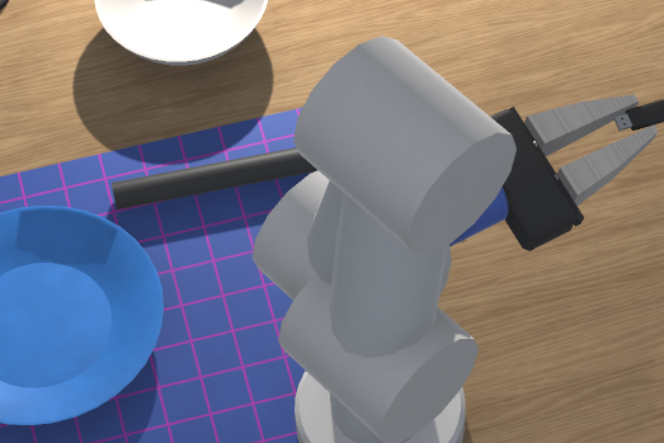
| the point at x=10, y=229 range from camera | 7.2 ft |
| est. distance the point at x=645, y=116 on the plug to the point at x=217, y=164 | 1.3 ft |
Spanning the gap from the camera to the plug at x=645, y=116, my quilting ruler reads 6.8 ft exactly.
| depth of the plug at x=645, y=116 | 6.8 ft |
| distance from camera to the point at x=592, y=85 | 7.4 ft |
